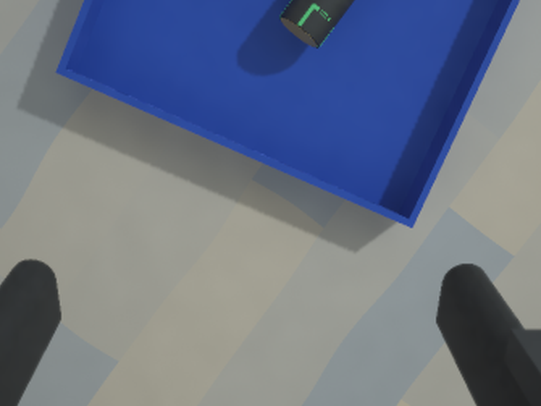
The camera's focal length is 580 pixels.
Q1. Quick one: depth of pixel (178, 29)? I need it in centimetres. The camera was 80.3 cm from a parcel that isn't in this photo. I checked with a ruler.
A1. 21.3 cm

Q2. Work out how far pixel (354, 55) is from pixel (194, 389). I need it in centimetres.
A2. 14.7 cm

